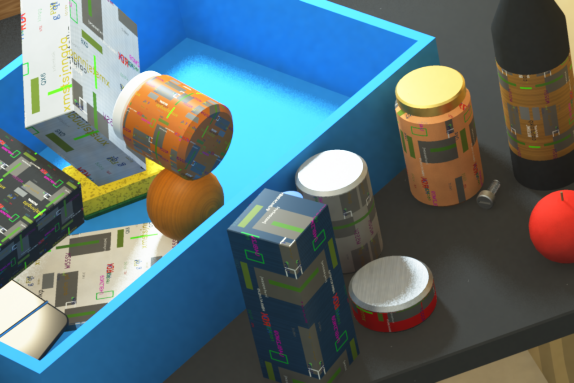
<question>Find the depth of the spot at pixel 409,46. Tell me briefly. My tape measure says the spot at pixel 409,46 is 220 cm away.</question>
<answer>From what you told me, 220 cm.</answer>
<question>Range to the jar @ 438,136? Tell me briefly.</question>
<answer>The camera is 211 cm from the jar @ 438,136.</answer>
